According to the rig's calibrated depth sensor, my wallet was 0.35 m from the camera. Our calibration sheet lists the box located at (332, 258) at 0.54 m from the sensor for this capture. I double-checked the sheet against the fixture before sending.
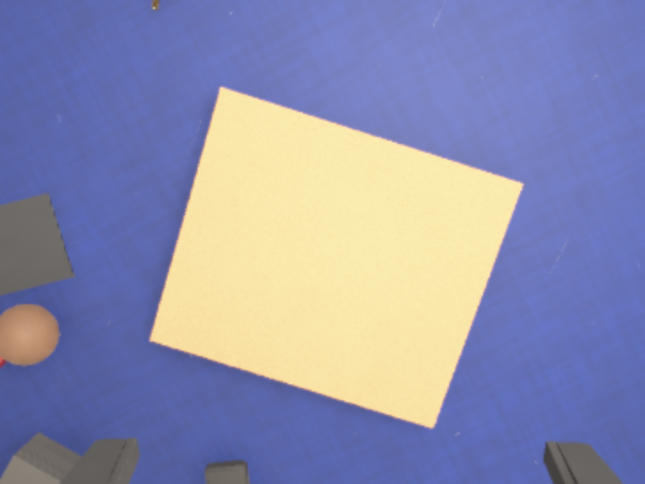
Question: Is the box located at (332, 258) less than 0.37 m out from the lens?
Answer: No

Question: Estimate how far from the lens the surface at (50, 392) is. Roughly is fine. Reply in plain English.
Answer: It's 0.59 m away.

